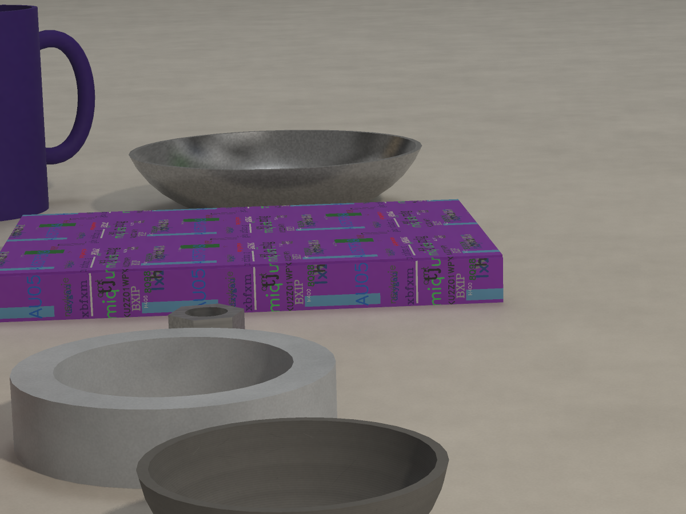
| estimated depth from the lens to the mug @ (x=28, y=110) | 100 cm |
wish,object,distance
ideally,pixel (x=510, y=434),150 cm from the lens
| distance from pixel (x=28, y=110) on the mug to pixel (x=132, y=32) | 143 cm |
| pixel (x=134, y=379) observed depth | 62 cm |
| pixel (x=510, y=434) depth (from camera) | 58 cm |
